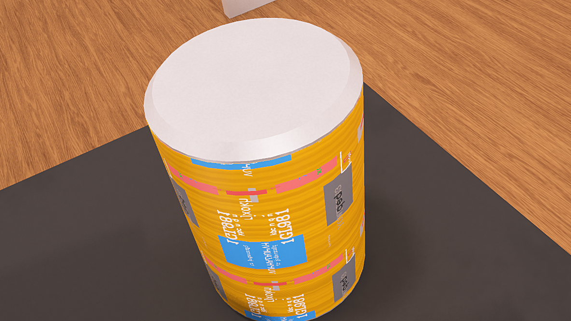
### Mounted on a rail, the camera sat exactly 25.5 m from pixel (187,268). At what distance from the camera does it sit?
That 25.5 m doesn't fit this picture. I'd estimate 25.5 centimetres.

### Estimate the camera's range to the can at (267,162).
15.3 centimetres

